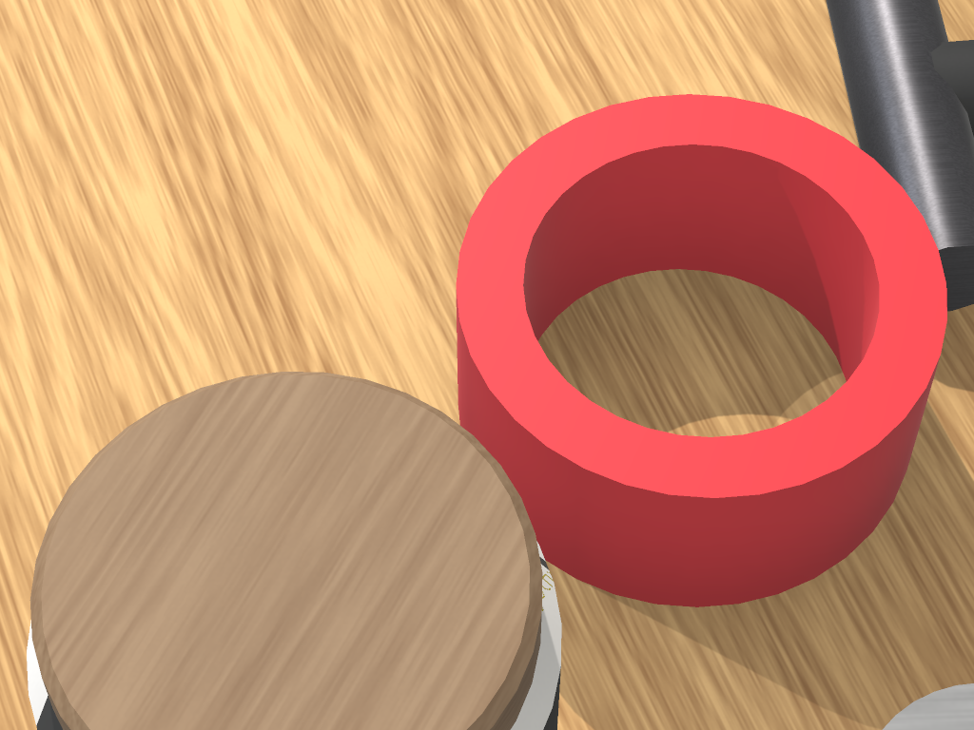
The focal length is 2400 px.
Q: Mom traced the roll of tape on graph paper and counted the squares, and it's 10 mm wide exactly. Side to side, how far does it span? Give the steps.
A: 10 mm can't be right, so I'll go by the picture.
Depth ≈ 50.7 cm
Endpoints: (457, 350), (941, 350)
Size in the image = 941 - 457 = 484 px
Real size = depth * size in the image / focal length = 50.7 * 484 / 2400 = 10.2 cm
